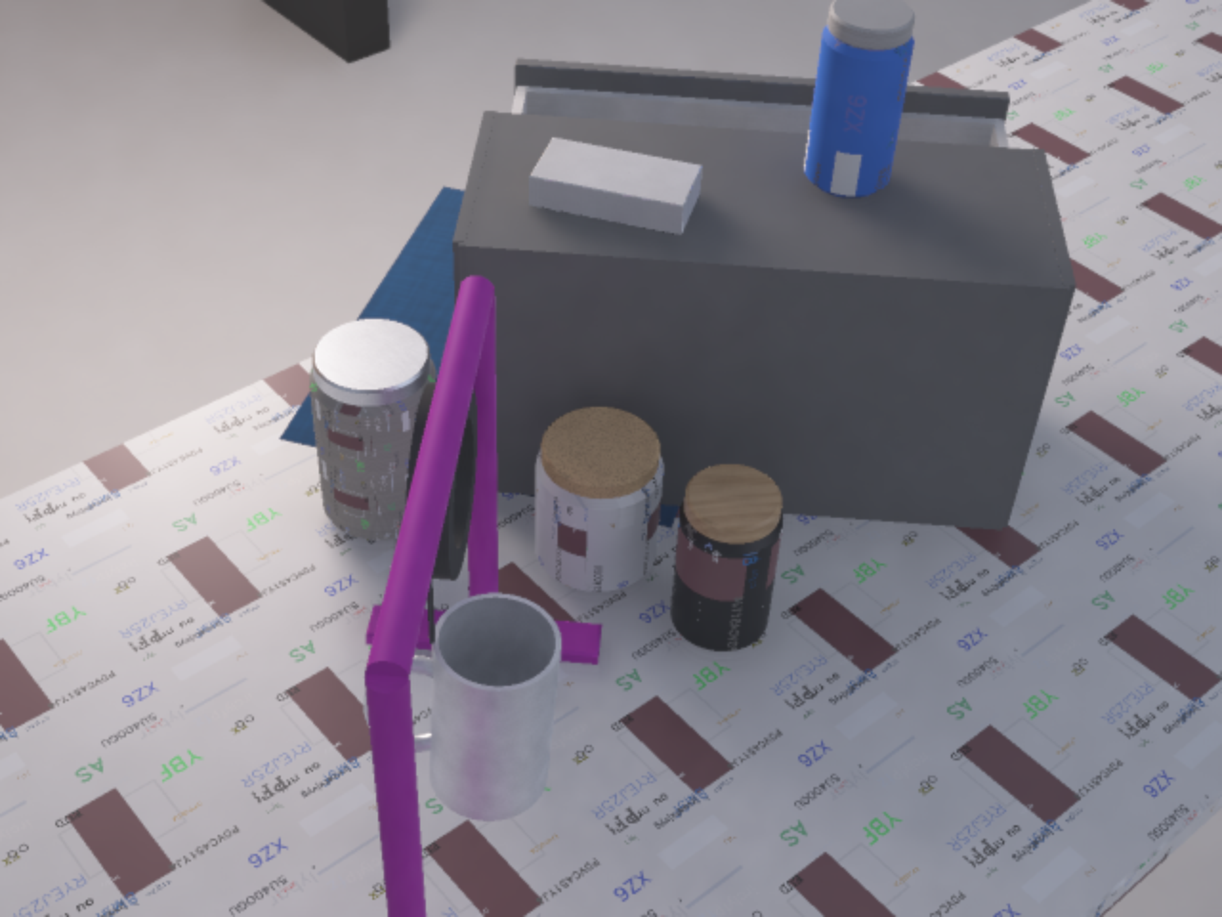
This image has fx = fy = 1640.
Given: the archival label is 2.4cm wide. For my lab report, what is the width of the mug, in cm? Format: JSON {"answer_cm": 6.4}
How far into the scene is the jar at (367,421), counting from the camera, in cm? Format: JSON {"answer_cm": 111.8}
